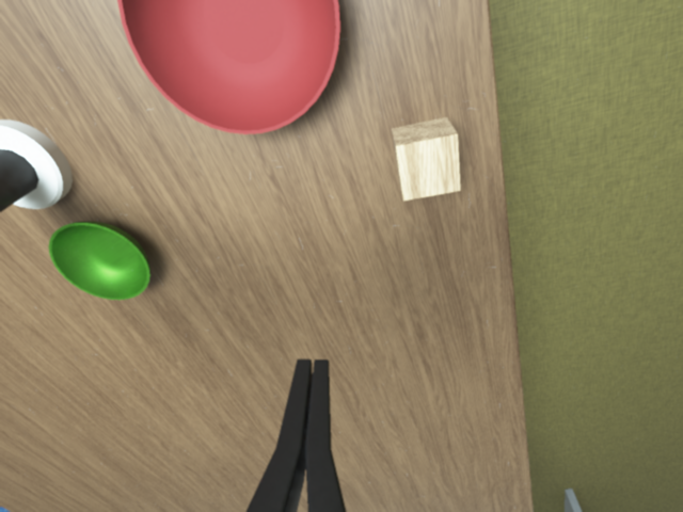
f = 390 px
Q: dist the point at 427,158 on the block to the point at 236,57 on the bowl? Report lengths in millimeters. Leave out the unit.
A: 189
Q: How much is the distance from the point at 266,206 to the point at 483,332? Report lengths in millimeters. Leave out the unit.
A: 338
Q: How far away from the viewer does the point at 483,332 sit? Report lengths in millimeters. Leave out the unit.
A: 534
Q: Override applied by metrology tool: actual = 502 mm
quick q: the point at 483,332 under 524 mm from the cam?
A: Yes
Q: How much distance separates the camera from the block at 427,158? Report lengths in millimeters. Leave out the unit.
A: 320
